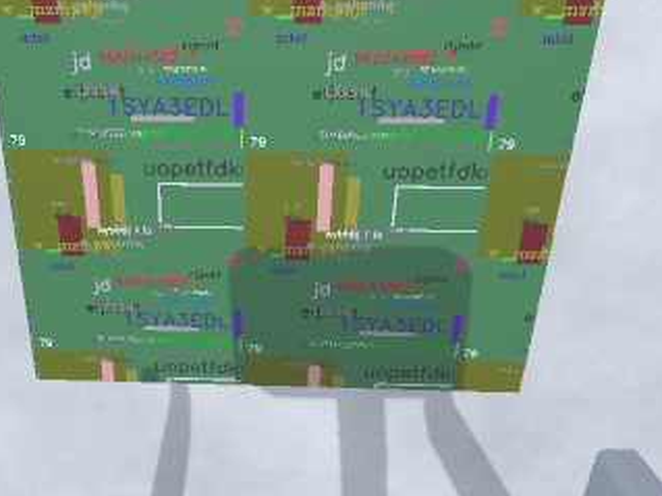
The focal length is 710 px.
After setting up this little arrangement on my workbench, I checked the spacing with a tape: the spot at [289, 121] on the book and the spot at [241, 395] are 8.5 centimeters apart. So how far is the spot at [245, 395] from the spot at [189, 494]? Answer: Around 3.9 centimeters
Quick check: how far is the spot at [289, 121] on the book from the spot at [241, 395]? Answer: 8.5 centimeters
